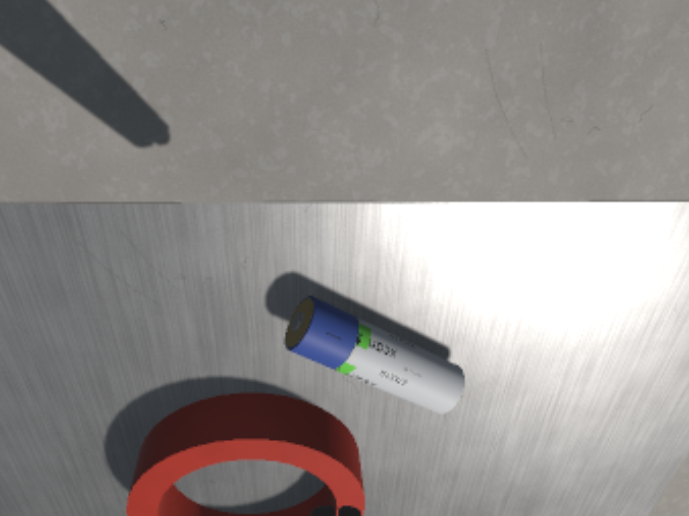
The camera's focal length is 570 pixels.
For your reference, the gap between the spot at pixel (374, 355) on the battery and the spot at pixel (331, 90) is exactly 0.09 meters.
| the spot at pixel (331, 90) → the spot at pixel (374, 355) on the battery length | 0.09 meters |
